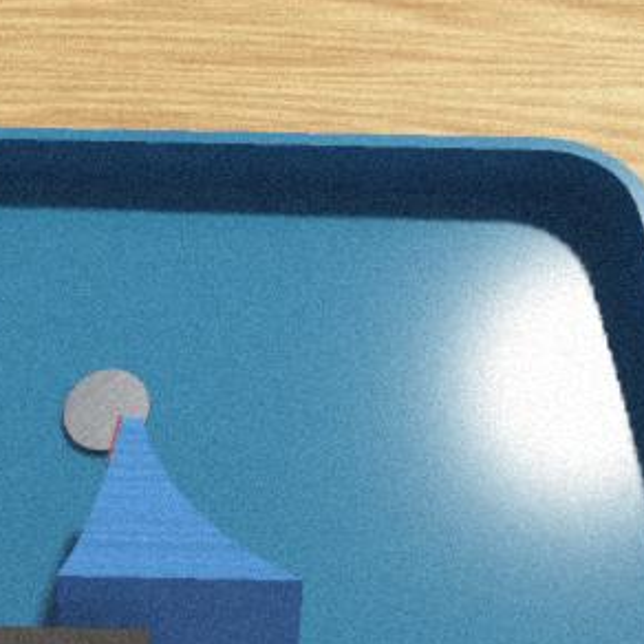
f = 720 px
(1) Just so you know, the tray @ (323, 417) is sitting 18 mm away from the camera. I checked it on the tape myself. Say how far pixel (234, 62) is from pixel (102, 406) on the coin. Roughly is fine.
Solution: 14 centimeters
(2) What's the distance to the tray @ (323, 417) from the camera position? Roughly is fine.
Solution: I think there's been a mix-up: it looks like 18 centimeters, not 18 mm.
